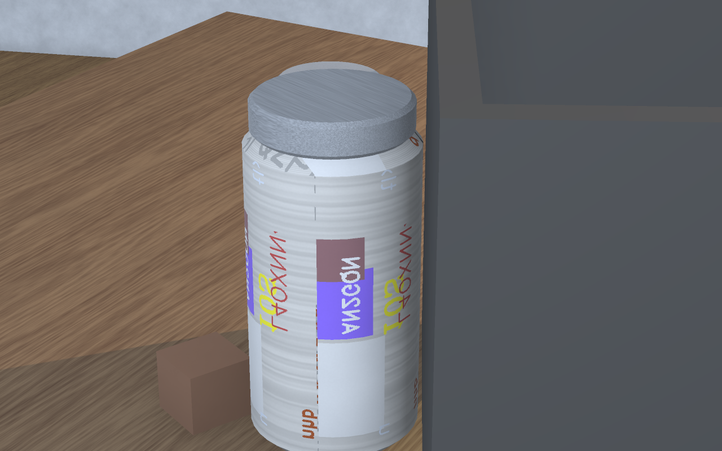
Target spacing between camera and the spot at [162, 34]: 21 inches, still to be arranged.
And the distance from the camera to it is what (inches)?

158.3

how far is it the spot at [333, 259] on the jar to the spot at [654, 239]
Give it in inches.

8.5

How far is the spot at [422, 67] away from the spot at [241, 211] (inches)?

11.1

